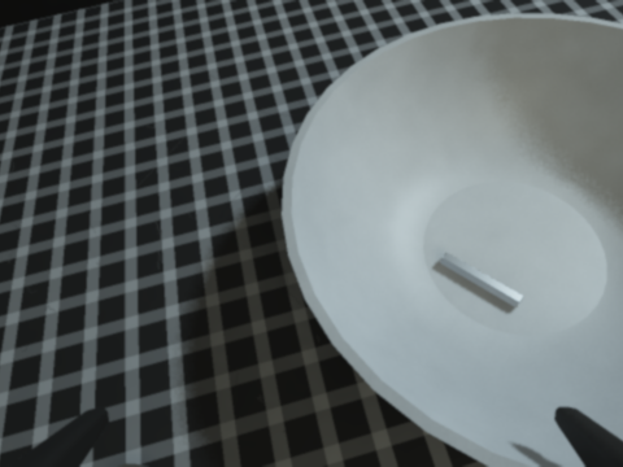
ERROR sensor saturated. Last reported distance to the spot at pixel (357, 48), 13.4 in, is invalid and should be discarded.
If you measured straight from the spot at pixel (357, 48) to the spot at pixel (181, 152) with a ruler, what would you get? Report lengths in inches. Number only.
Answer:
4.7
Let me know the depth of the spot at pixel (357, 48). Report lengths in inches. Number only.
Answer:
9.6
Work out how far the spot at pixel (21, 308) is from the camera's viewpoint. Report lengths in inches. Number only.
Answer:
7.2
